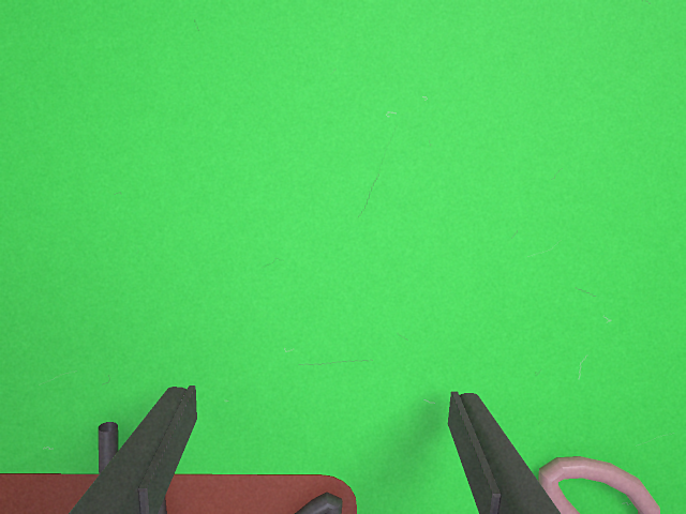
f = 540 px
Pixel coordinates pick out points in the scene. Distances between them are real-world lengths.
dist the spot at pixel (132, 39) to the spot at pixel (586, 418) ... 174 mm
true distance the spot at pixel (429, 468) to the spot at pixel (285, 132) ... 115 mm
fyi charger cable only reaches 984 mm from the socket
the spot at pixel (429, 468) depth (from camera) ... 175 mm
